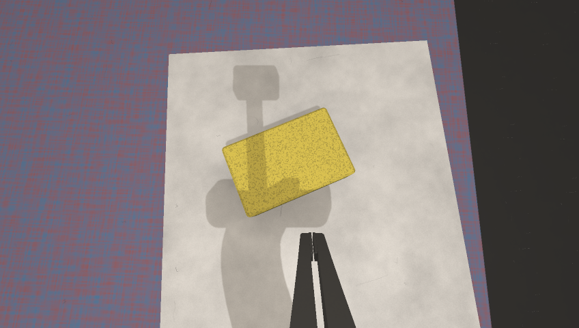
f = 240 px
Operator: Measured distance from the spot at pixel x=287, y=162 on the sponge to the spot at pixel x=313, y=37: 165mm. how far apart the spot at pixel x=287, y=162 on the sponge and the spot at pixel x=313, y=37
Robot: 165mm
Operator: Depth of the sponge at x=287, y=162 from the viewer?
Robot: 227mm
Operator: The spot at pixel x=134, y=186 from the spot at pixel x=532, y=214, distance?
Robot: 1446mm
